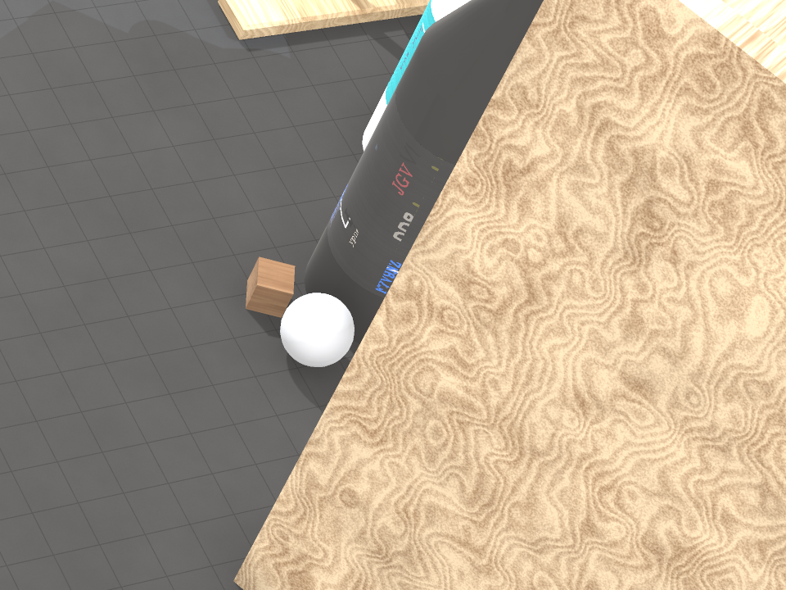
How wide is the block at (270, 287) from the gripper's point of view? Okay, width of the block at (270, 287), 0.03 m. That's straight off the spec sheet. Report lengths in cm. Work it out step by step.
True size ≈ 3.0 cm (given)
No estimate is needed, so the answer is 3.0 cm.
